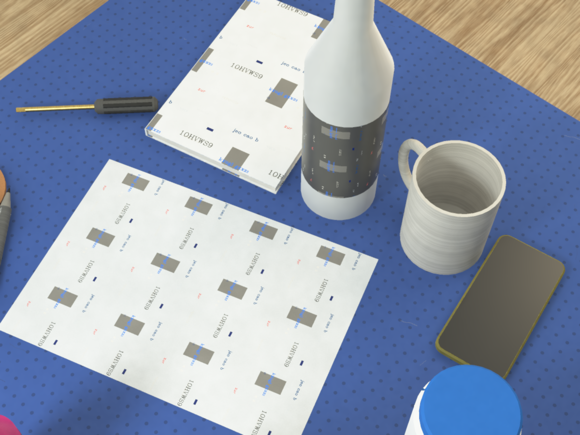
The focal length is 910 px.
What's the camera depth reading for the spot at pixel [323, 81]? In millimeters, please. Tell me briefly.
About 748 mm.
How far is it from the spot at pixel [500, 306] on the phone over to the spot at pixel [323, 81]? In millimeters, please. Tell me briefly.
Roughly 276 mm in a straight line.
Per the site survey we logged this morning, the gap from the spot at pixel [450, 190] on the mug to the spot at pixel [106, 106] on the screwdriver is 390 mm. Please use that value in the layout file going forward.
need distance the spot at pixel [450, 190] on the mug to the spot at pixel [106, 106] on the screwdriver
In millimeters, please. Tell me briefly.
390 mm
